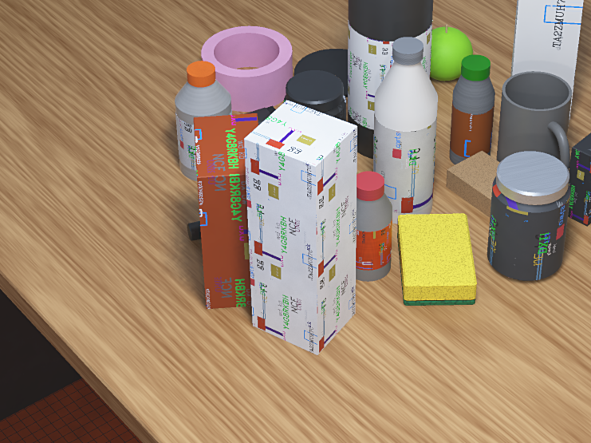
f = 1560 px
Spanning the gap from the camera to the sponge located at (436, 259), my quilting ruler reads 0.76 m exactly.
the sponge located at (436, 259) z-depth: 0.76 m
